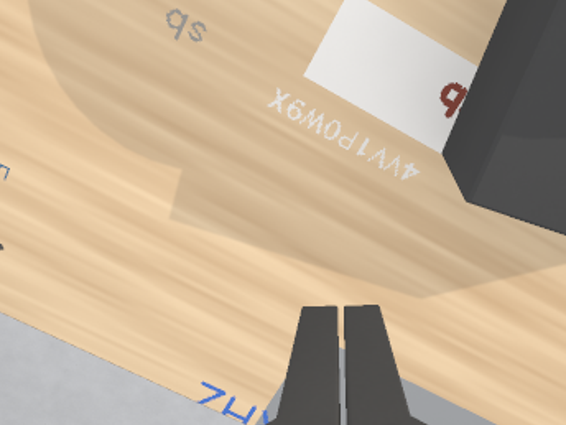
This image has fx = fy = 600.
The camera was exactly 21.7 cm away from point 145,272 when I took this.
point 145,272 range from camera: 21.7 cm
